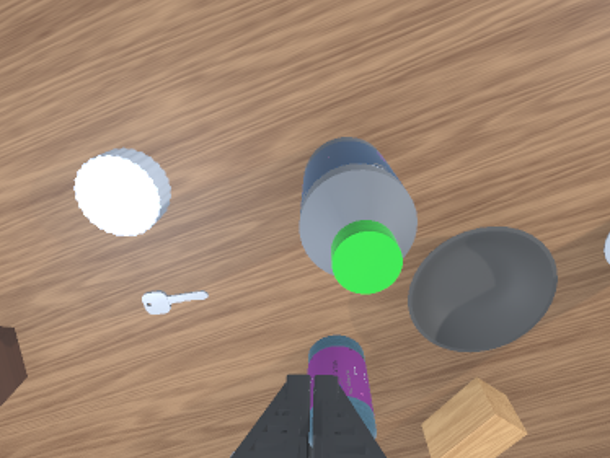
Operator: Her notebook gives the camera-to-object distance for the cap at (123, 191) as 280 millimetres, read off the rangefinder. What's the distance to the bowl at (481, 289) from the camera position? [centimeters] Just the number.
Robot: 32.5
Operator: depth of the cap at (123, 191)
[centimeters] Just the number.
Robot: 28
